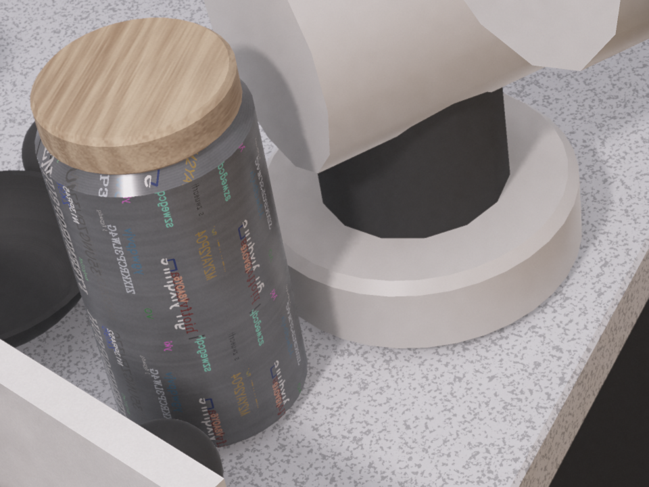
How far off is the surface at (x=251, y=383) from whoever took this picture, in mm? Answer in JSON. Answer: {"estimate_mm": 609}
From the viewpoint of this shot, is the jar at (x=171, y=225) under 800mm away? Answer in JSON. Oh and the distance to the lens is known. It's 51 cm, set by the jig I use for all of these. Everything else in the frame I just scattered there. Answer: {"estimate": true}
